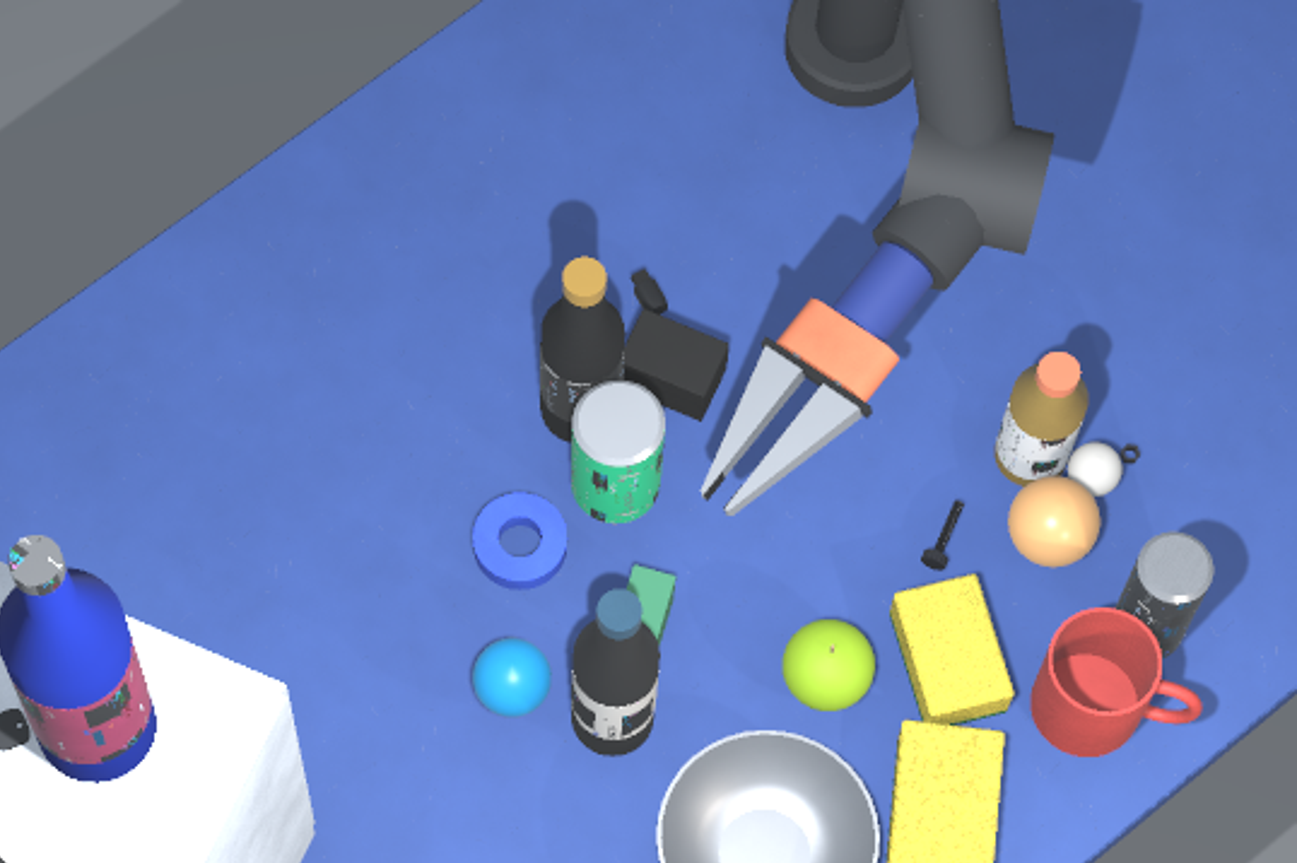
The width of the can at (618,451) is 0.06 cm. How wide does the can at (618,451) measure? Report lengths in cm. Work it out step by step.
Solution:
0.06 cm can't be right, so I'll go by the picture.
Depth ≈ 257.0 cm
Edge pixels: (572, 451), (661, 451)
Apparent span = 661 - 572 = 89 px
Focal length ≈ 3630 px
Actual span = depth × apparent span / focal length = 257.0 × 89 / 3630 = 6.3 cm
